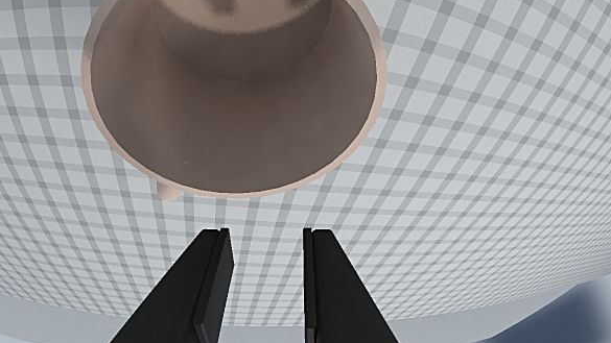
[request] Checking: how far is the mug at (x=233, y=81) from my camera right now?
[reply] approx. 169 mm
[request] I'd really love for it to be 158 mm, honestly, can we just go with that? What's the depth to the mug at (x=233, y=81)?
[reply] approx. 169 mm
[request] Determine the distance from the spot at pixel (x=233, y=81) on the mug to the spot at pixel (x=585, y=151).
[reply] approx. 321 mm
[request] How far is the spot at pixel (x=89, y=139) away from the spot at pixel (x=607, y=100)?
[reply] approx. 396 mm
